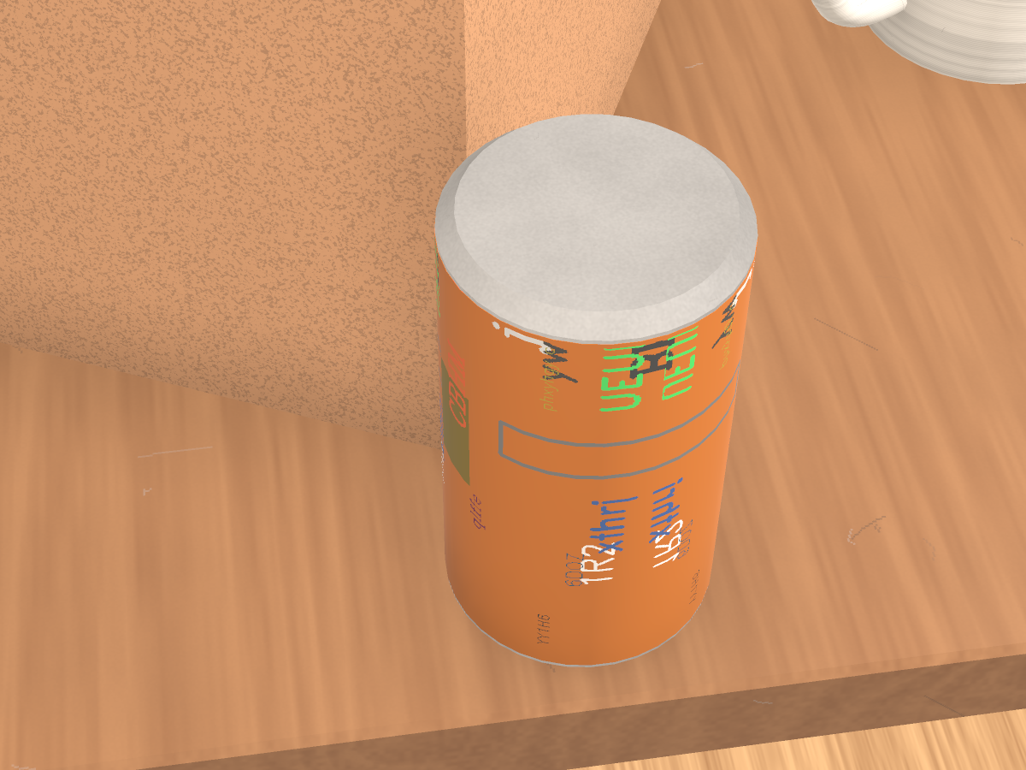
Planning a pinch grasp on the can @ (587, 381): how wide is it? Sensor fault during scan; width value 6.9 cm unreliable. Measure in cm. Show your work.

Depth ≈ 41.9 cm
Edge pixels: (439, 390), (736, 390)
Size in the image = 736 - 439 = 297 px
Focal length ≈ 1950 px
Physical size = depth × size in the image / focal length = 41.9 × 297 / 1950 = 6.4 cm
